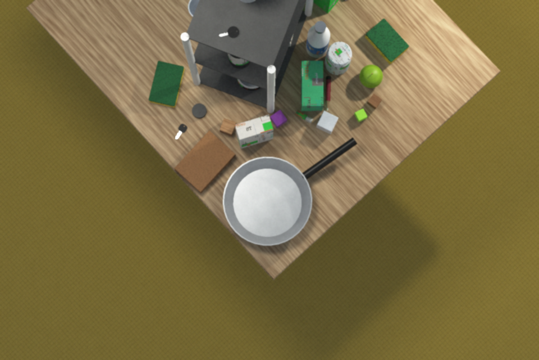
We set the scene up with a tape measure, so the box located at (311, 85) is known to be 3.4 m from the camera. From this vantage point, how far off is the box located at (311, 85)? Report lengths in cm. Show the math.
Distance from the camera ≈ 340.0 cm (as stated)
Answer: 340.0 cm
